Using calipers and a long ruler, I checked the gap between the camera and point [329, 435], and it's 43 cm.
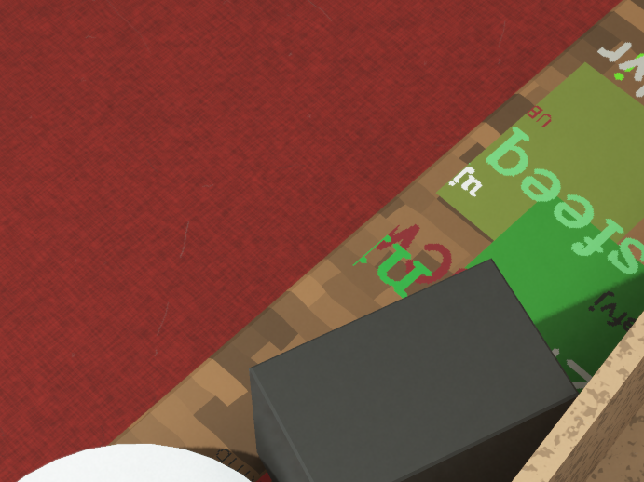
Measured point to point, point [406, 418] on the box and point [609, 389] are 6 cm apart.
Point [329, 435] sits 43 cm from the camera.
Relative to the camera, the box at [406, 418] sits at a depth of 43 cm.
